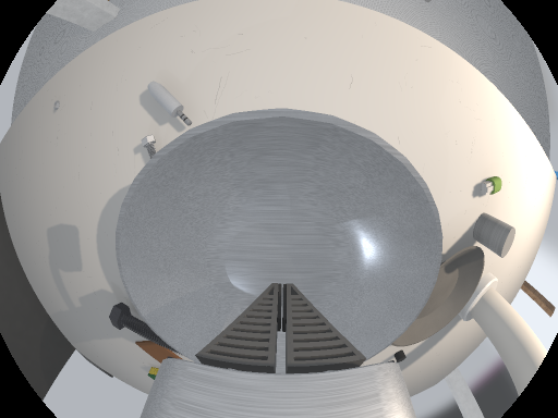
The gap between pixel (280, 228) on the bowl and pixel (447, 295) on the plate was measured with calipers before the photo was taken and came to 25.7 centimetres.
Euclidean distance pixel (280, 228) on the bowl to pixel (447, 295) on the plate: 25.7 centimetres
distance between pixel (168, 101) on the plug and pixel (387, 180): 14.6 centimetres
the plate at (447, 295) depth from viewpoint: 16.9 centimetres
